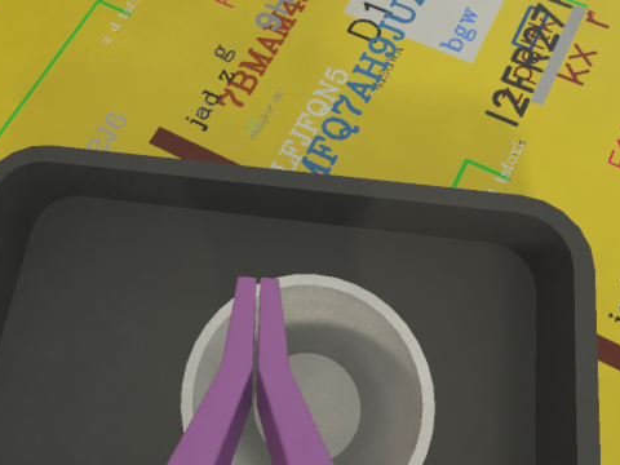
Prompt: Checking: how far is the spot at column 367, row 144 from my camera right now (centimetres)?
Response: 26.5 cm.

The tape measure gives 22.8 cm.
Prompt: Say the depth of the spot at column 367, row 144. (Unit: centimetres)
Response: 22.8 cm.

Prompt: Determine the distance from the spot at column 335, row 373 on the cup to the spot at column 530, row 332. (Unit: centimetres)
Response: 6.7 cm.

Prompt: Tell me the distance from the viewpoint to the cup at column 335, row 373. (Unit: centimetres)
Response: 19.4 cm.

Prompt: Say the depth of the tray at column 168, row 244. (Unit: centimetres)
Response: 21.2 cm.

